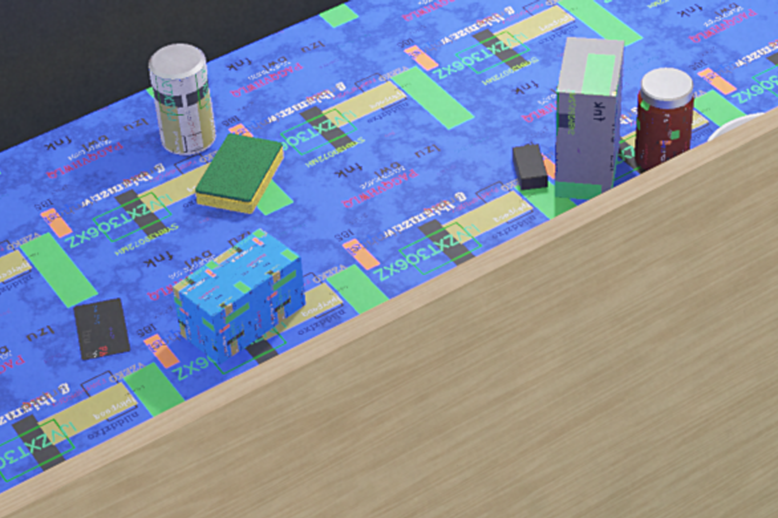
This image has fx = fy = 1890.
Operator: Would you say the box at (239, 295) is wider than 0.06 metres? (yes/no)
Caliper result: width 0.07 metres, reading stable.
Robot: Yes.
